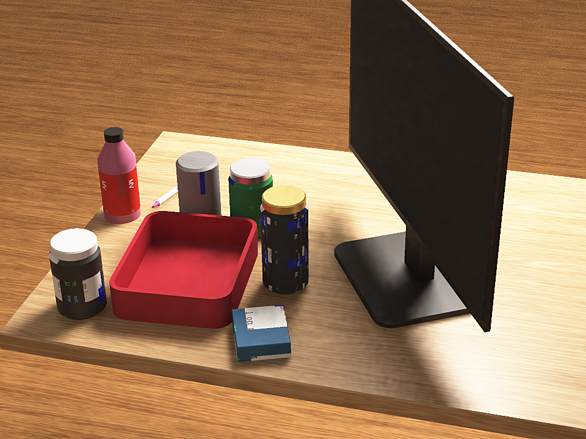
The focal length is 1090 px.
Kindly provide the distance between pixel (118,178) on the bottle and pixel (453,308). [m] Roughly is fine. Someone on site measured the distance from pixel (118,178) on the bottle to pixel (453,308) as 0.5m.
0.5m.

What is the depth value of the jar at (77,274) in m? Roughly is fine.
About 1.3m.

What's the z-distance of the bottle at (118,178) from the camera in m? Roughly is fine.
About 1.5m.

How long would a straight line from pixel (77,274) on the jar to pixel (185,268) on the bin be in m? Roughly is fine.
About 0.2m.

